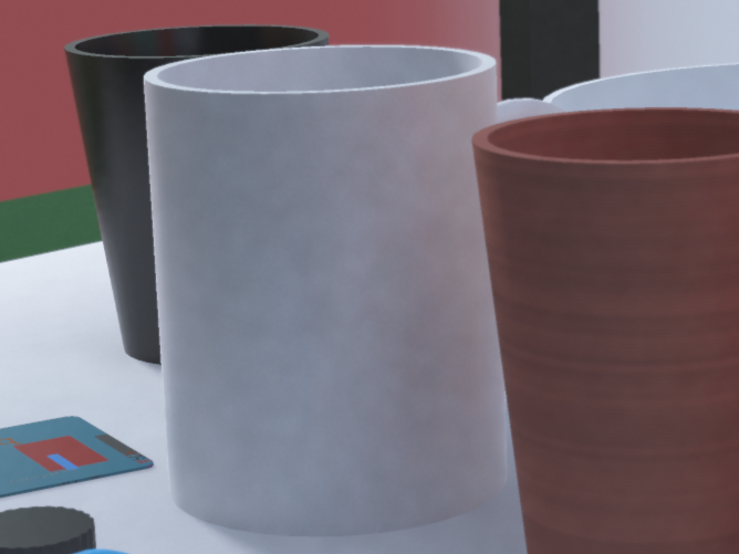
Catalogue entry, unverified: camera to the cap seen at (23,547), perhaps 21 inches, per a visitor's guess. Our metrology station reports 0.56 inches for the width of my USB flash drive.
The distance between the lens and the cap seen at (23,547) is 18.5 inches.
